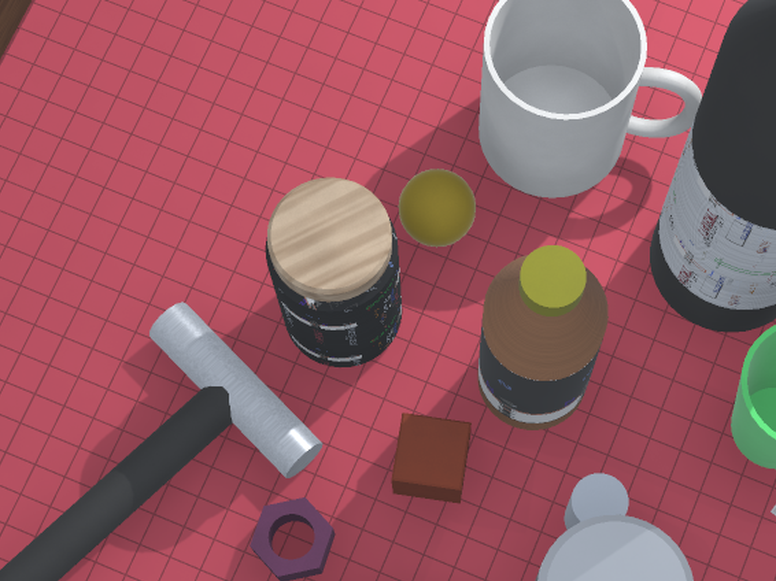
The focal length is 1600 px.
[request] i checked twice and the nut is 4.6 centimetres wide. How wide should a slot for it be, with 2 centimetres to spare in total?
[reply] 6.6 centimetres.
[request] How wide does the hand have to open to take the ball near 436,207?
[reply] 4.1 centimetres.
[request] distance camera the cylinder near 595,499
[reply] 82.1 centimetres.
